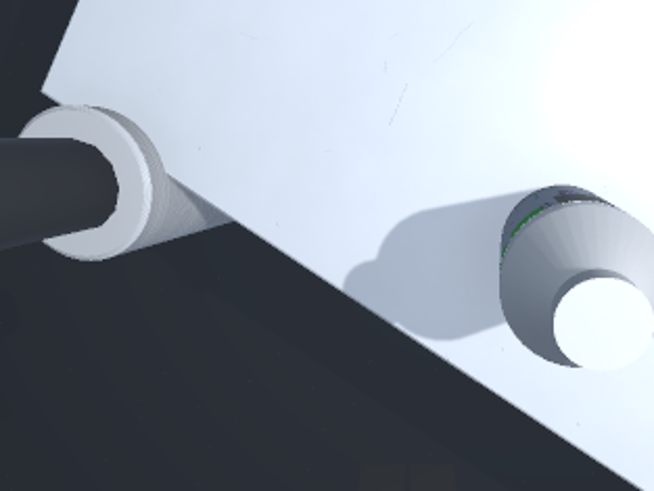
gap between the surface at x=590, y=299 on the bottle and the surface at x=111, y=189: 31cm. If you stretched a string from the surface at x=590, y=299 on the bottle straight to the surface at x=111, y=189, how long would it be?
31cm
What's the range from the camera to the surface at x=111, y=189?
41cm
